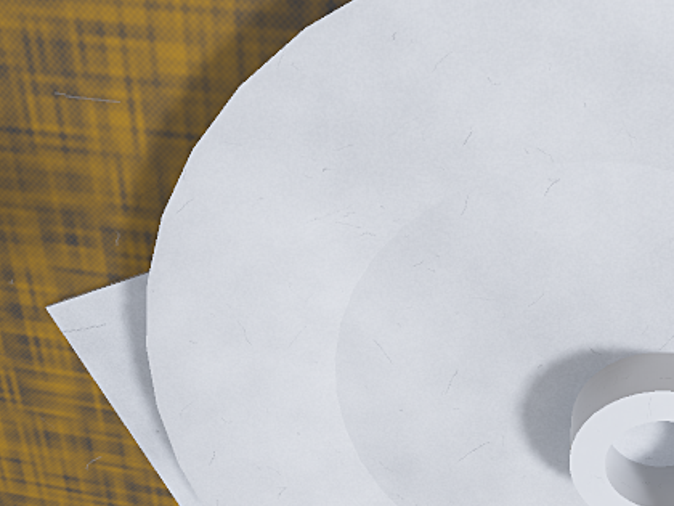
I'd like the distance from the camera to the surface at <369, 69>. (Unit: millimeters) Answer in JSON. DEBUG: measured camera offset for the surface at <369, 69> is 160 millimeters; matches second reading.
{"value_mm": 160}
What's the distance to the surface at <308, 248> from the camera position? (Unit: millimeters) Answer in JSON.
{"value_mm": 184}
